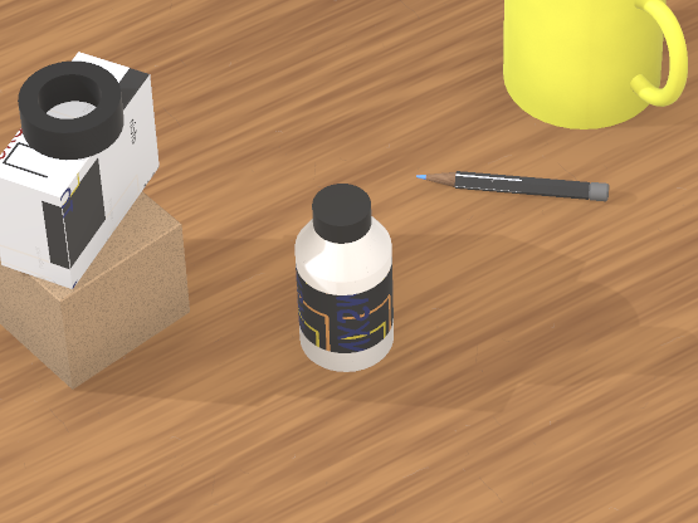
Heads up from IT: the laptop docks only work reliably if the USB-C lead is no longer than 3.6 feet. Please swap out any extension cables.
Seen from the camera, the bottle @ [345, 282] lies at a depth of 5.2 feet.
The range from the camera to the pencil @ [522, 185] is 5.6 feet.
